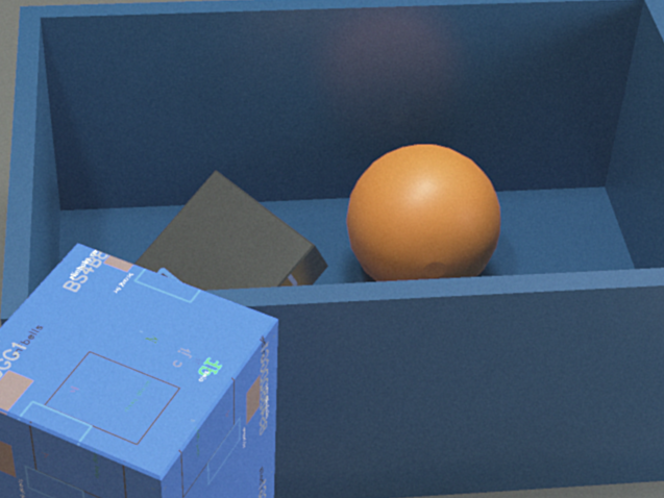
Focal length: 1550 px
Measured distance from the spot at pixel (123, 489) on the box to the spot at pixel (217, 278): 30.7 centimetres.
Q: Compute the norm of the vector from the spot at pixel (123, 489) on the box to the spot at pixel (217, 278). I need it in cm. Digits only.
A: 30.7
